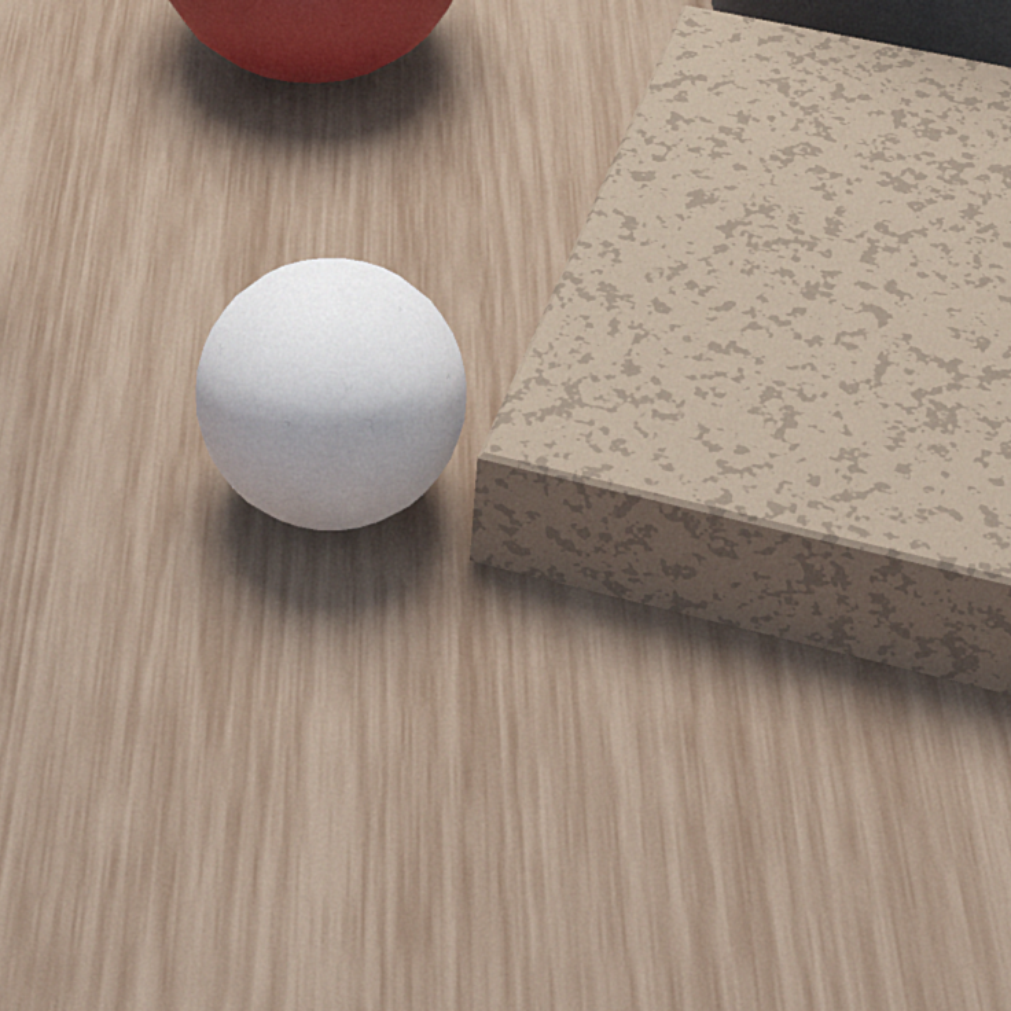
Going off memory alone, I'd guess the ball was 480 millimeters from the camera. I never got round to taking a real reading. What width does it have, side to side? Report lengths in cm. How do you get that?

Distance ~ 39.6 cm
Opposite edges: (197, 394), (466, 394)
Apparent size = 466 - 197 = 269 px
Focal length ~ 2560 px
Physical size = distance * apparent size / focal length = 39.6 * 269 / 2560 = 4.2 cm
